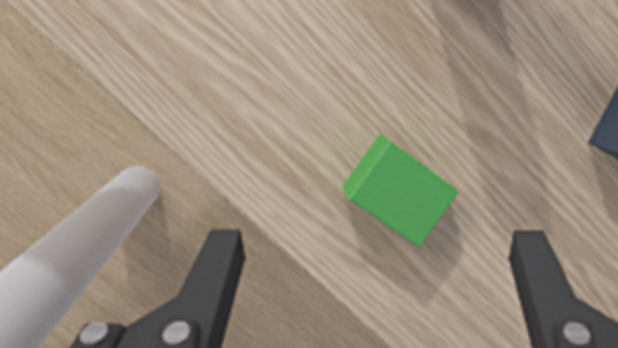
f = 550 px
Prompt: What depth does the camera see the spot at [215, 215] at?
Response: Maybe 1251 mm.

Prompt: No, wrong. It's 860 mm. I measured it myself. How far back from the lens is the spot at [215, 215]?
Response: 860 mm from the camera.

